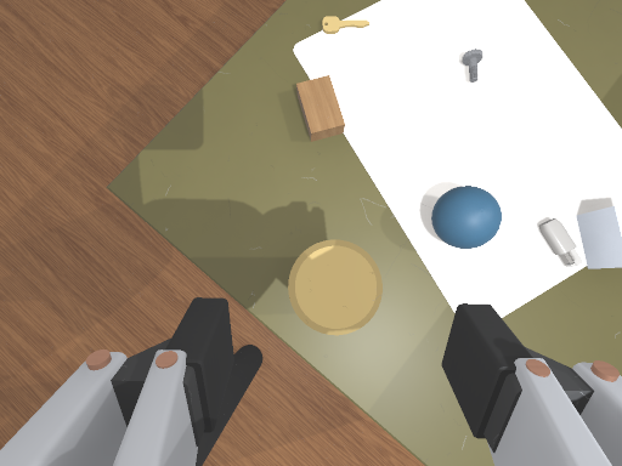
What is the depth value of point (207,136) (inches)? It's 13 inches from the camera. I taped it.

13 inches

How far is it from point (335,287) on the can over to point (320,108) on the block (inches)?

~8.1 inches

